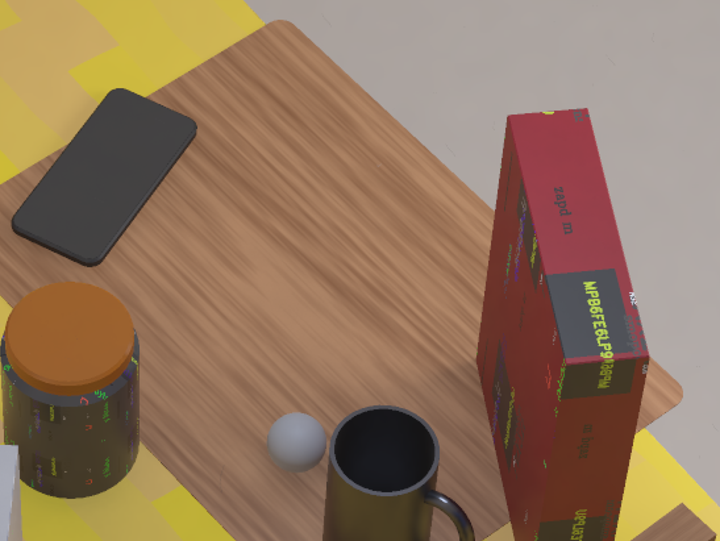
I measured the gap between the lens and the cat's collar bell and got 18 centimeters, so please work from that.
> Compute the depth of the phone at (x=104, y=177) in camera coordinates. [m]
Around 2.56 m
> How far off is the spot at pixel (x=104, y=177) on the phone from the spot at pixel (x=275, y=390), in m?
Around 0.21 m
